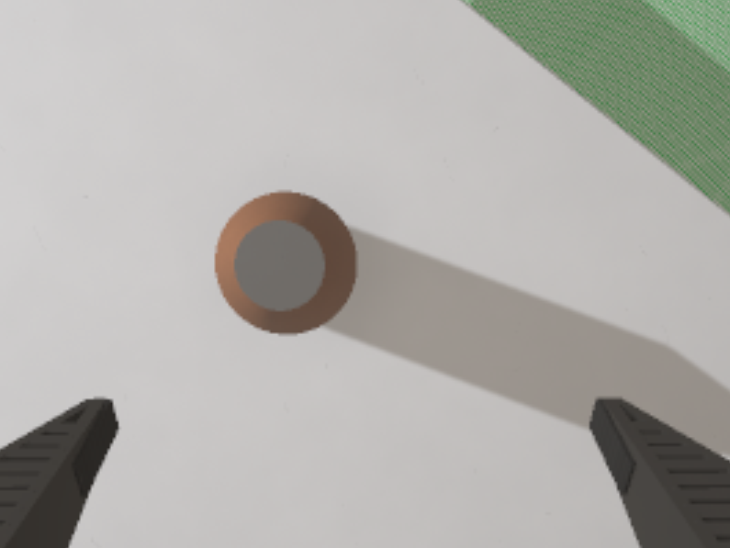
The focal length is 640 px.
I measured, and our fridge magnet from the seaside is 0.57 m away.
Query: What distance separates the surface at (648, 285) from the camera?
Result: 0.367 m
